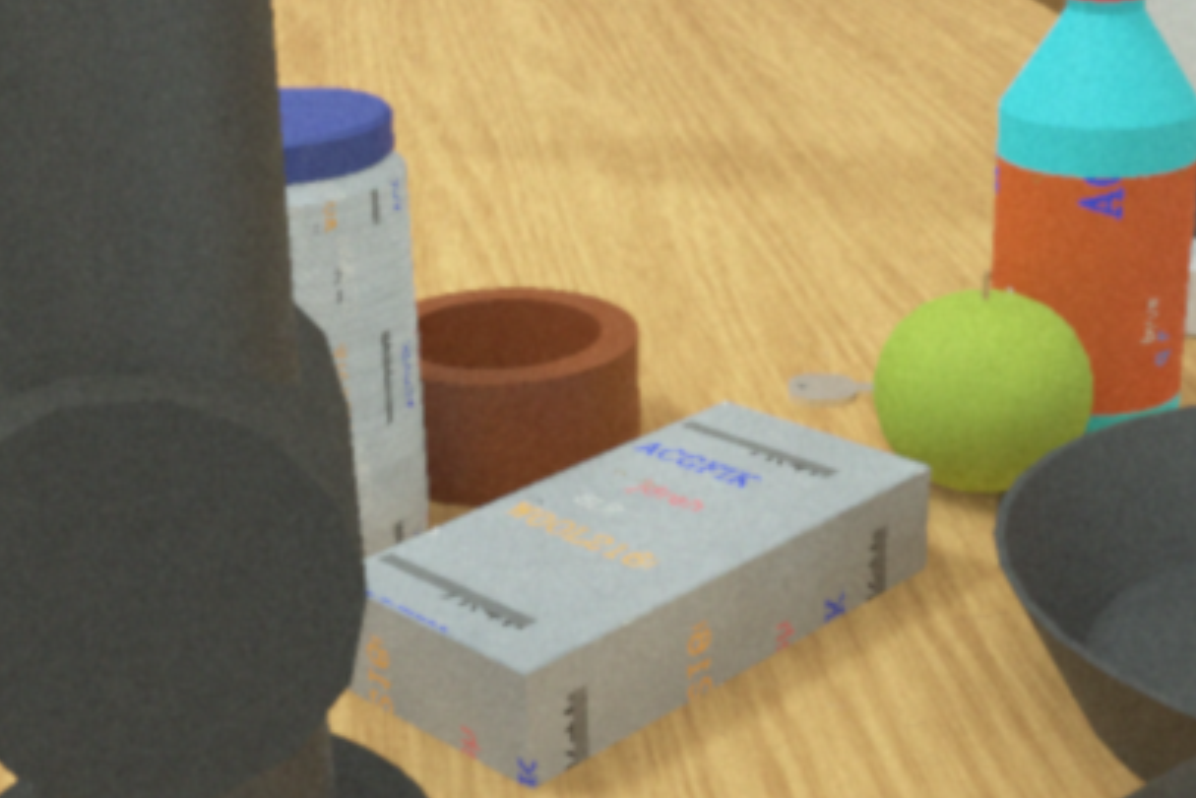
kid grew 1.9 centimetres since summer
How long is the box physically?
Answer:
19.5 centimetres
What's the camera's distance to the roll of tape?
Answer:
72.4 centimetres
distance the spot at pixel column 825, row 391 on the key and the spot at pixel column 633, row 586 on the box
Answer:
24.4 centimetres
